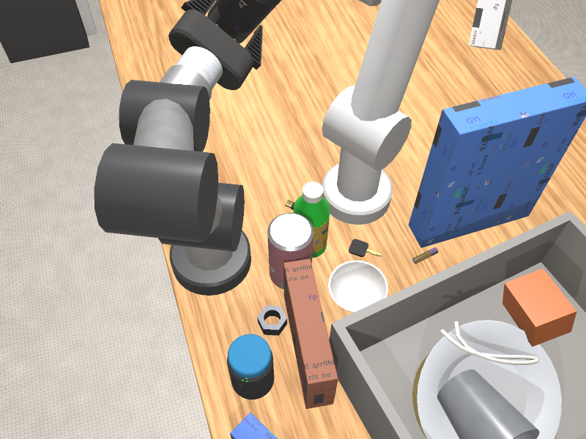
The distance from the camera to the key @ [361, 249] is 94.8 cm.
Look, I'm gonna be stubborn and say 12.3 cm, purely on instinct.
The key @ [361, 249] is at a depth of 94.8 cm.
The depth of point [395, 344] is 85.3 cm.
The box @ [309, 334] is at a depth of 75.8 cm.
